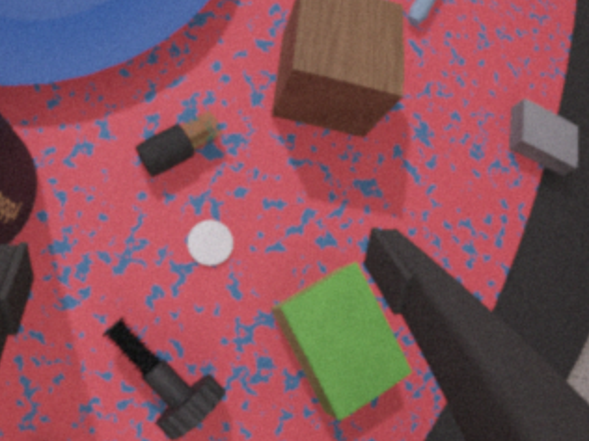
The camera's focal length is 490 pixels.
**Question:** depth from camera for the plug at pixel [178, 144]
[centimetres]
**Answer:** Relative to the camera, the plug at pixel [178, 144] sits at a depth of 19.4 centimetres.

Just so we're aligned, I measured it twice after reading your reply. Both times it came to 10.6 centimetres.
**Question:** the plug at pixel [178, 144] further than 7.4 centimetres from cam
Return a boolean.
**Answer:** True

